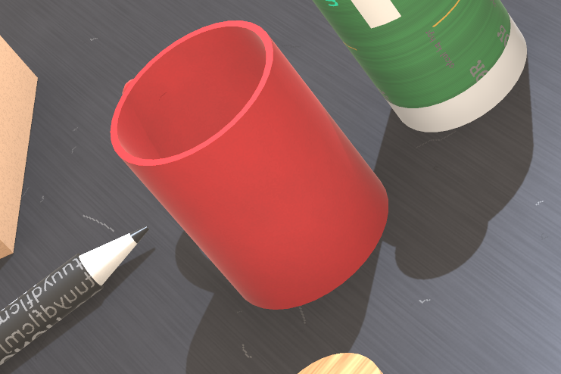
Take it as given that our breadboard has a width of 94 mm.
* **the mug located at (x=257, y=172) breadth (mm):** 70
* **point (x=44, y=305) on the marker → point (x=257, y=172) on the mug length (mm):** 150
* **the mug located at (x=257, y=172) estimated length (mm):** 114
